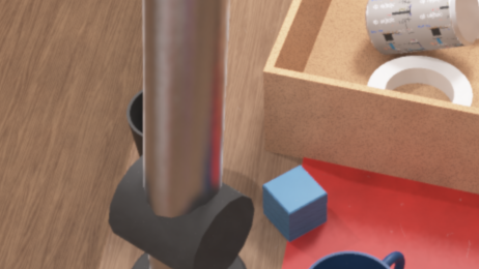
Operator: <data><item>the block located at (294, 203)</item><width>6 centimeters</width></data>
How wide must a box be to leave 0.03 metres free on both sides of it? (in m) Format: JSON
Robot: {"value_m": 0.12}
